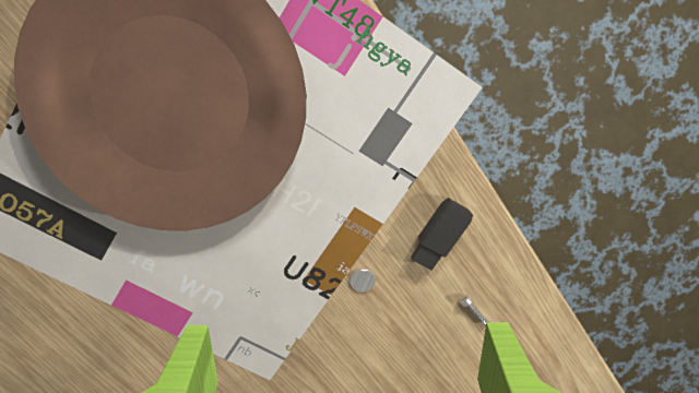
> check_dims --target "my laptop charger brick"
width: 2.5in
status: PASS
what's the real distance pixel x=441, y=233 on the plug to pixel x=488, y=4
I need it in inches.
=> Roughly 32.8in.
